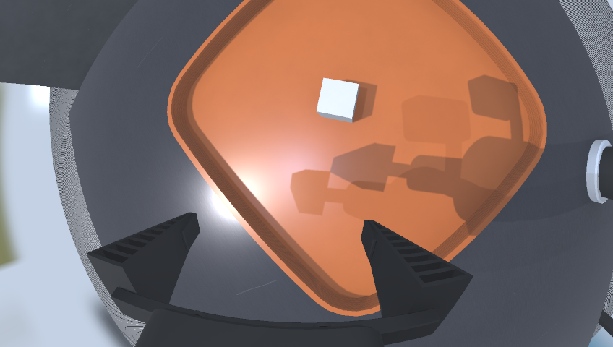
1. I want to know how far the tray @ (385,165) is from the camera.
186 millimetres
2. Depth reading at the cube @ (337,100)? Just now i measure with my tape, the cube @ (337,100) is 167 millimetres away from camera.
167 millimetres
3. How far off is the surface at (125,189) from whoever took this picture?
279 millimetres
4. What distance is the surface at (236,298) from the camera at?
248 millimetres
